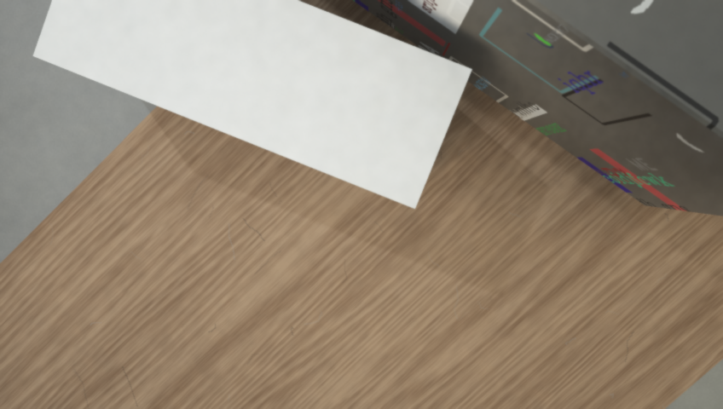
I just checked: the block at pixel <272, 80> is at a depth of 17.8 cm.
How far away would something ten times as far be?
178 cm
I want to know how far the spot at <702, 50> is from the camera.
13.2 cm
